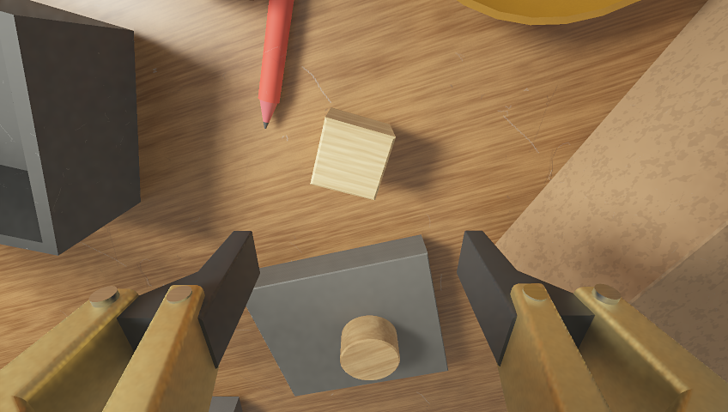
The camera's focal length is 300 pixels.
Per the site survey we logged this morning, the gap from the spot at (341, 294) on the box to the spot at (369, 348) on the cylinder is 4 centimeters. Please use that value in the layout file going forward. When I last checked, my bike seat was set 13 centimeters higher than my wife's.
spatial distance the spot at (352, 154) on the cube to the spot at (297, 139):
5.1 centimeters
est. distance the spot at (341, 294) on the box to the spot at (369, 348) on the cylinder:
4 centimeters
